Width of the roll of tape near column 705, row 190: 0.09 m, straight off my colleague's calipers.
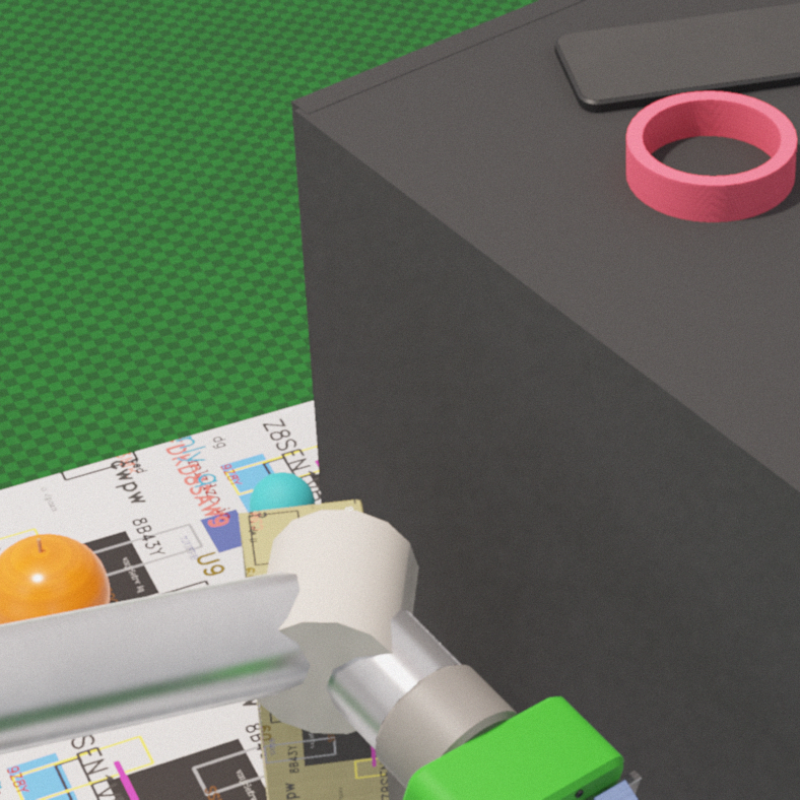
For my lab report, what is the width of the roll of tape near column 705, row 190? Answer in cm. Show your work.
True size = 9.0 cm (as stated)
Answer: 9.0 cm
